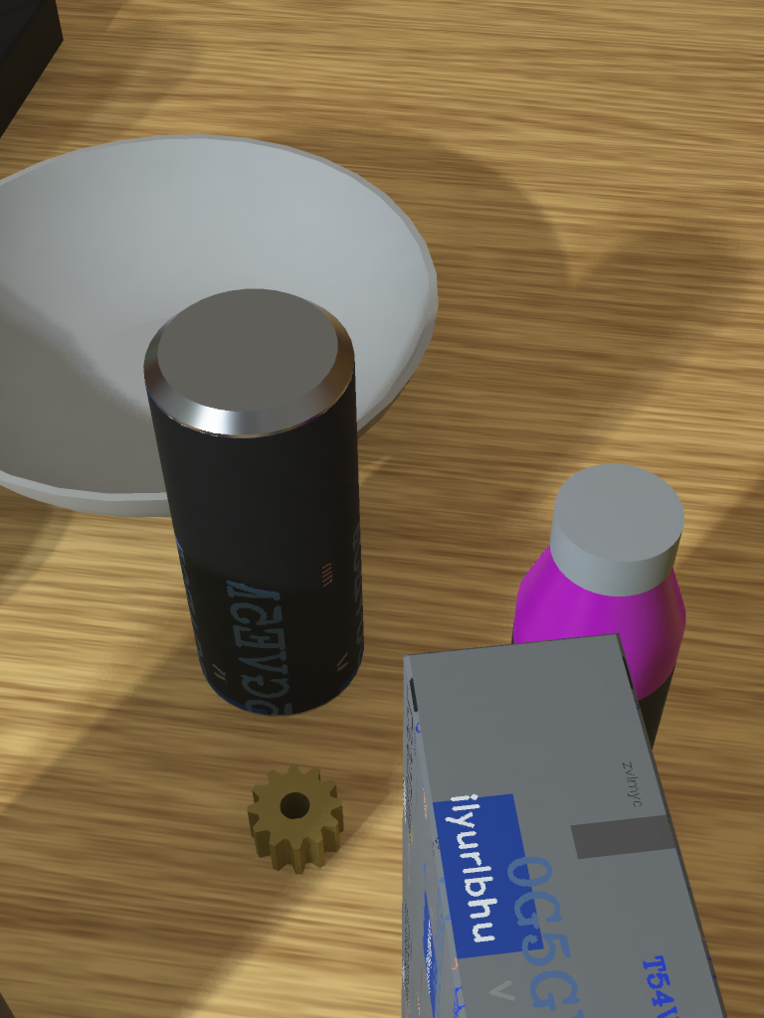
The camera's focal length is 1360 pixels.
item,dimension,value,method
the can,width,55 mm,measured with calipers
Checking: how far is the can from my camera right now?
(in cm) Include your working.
Physical span = 5.5 cm (given)
Endpoints: (169, 506), (358, 499)
Span in pixels = sqrt((358 - 169)^2 + (506 - 499)^2) = 189 px
Depth = focal length * physical span / span in pixels = 1360 * 5.5 / 189 = 39.6 cm
